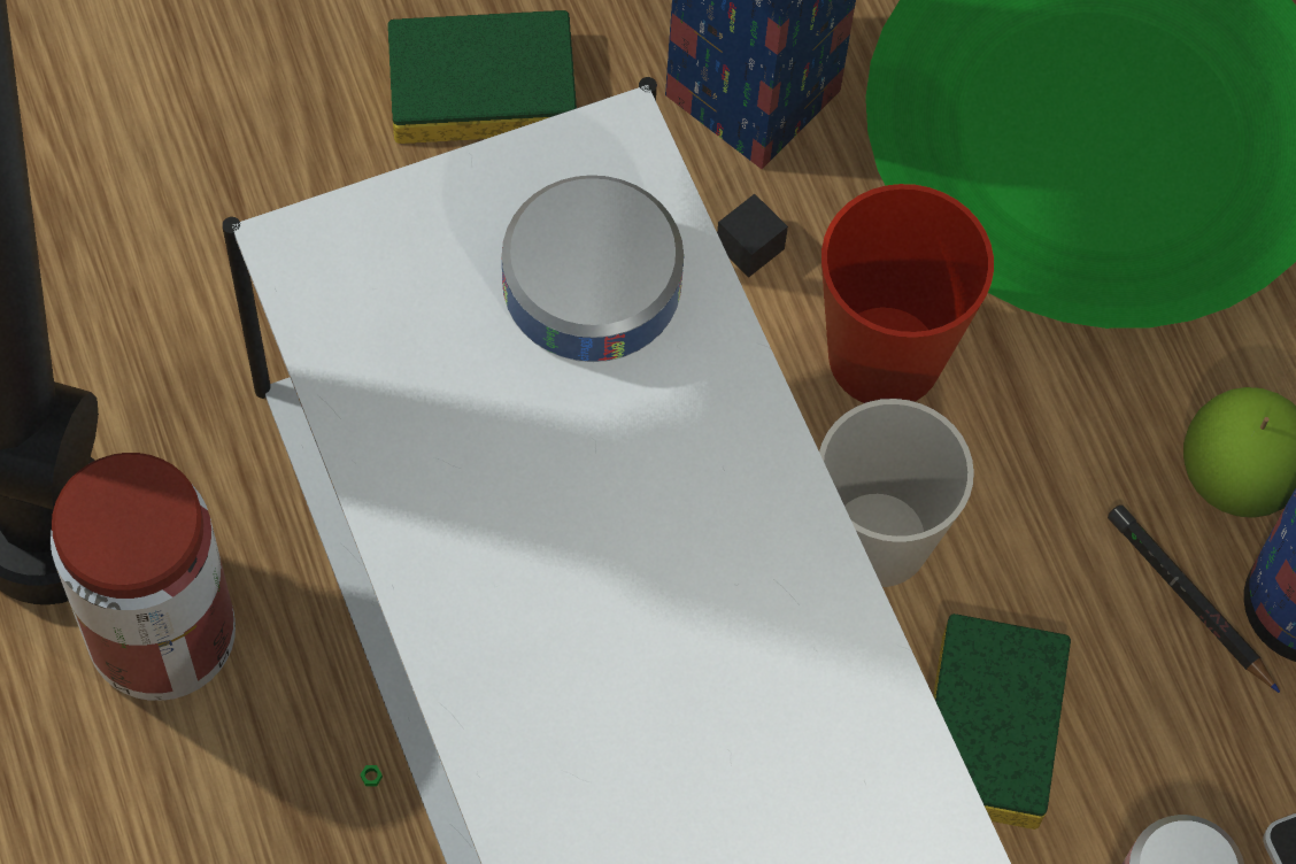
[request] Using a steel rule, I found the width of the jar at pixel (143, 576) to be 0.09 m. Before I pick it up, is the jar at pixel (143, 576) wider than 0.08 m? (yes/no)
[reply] Yes.
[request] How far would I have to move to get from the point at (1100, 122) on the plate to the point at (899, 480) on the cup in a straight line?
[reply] I get 0.32 m.
